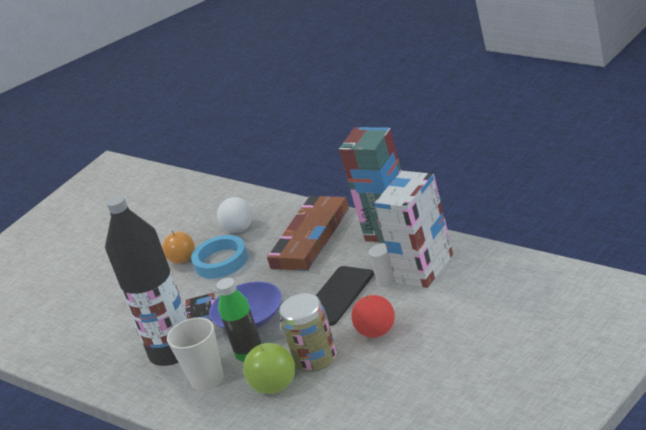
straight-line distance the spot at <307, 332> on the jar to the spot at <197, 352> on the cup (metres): 0.2
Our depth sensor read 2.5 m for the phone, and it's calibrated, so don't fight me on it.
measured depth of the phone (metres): 2.5
